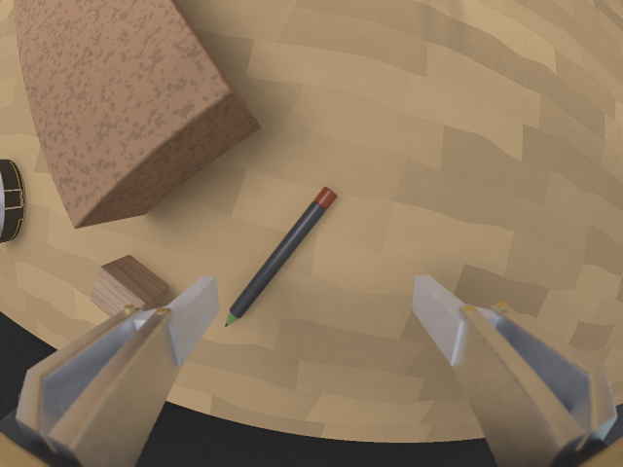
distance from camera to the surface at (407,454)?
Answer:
55.6 cm.
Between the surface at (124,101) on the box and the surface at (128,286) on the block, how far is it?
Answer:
11.4 cm.
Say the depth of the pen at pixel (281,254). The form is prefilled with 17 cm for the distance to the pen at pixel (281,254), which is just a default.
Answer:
18.3 cm.
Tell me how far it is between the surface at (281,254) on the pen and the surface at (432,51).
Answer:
18.1 cm.
